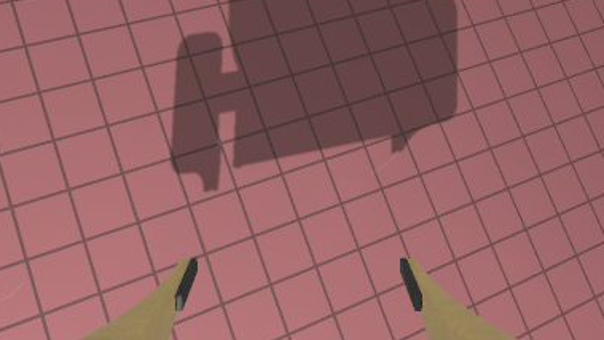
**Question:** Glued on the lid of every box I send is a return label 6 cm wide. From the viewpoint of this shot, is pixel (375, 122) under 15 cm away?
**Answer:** No

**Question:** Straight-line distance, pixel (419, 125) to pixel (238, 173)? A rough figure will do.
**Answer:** Roughly 8 cm

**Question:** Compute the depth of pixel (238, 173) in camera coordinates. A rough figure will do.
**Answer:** Roughly 21 cm

